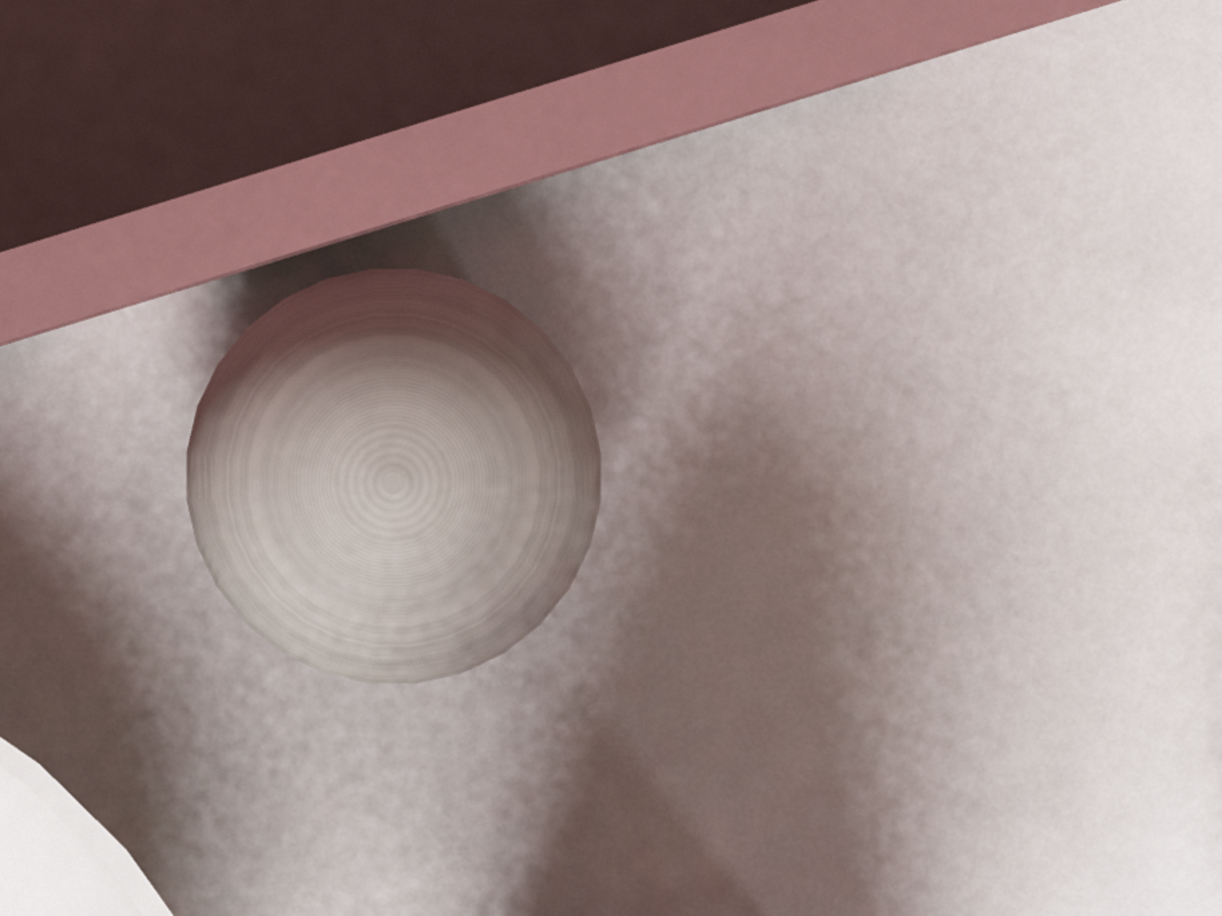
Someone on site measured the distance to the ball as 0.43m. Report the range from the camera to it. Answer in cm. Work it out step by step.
Distance from the camera = 43.0 cm (as stated)
No estimate is needed, so the answer is 43.0 cm.
